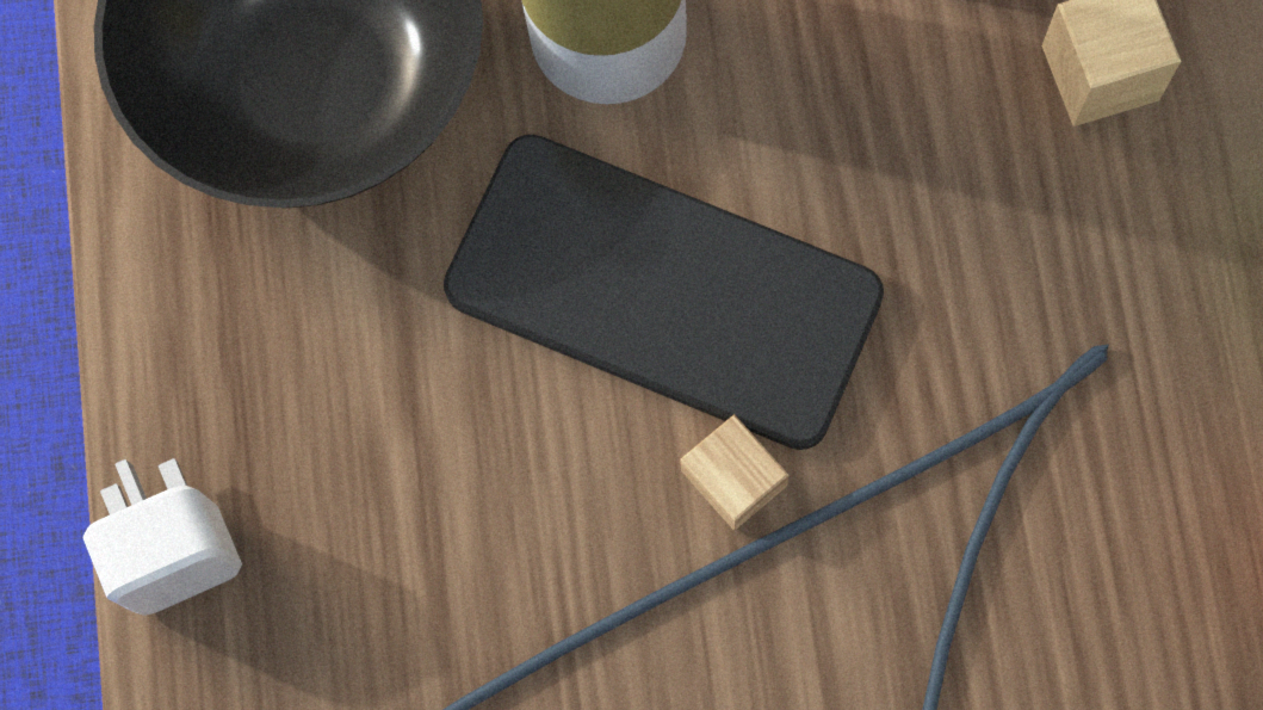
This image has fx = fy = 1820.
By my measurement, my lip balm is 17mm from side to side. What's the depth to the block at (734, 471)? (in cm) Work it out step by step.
Physical size ≈ 2.8 cm
Edge pixels: (705, 498), (763, 446)
Size in pixels = √((763 − 705)² + (498 − 446)²) = 78 px
Depth = focal length × physical size ÷ size in pixels = 1820 × 2.8 ÷ 78 = 65.3 cm
